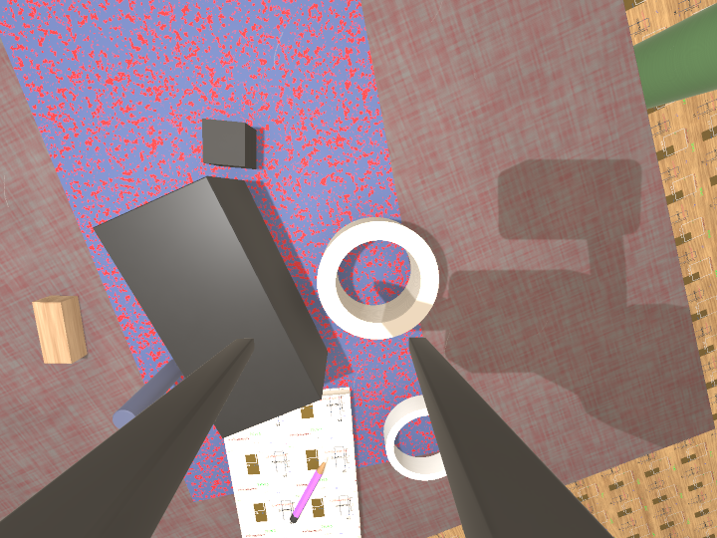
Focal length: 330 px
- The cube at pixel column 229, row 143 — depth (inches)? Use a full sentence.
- Along the camera's viewing axis, the cube at pixel column 229, row 143 is 10.7 in out.
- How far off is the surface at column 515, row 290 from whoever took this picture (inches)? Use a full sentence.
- The depth of the surface at column 515, row 290 is 13.6 in.
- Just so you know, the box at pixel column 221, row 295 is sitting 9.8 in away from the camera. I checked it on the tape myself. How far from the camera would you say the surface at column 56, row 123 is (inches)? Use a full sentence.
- Relative to the camera, the surface at column 56, row 123 sits at a depth of 11.7 in.
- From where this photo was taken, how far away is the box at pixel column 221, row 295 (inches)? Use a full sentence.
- Relative to the camera, the box at pixel column 221, row 295 sits at a depth of 9.8 in.
